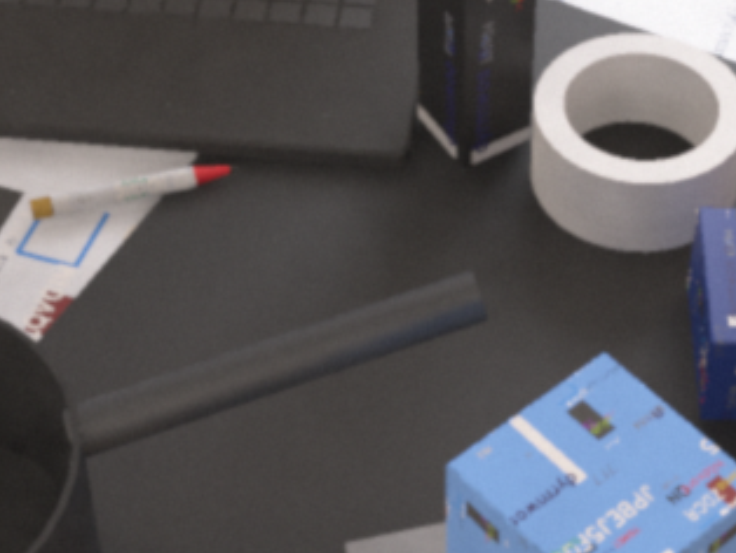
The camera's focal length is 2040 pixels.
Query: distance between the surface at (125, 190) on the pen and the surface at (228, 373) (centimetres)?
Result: 22.5 cm
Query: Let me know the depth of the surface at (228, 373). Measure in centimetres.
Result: 81.2 cm
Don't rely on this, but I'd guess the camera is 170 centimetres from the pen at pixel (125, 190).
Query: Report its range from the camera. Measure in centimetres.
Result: 101.2 cm
